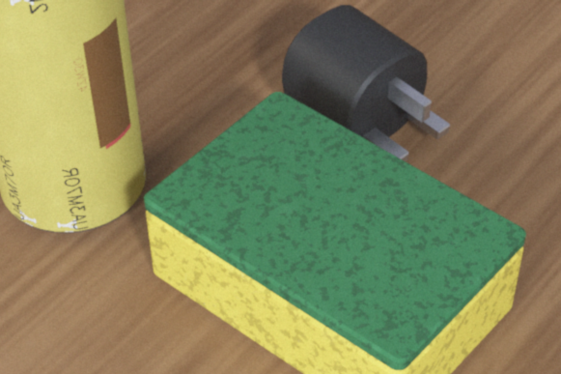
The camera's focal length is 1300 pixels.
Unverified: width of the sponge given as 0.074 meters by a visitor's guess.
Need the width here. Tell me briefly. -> About 0.077 meters across.
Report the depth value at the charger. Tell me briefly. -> The depth is 0.469 meters.
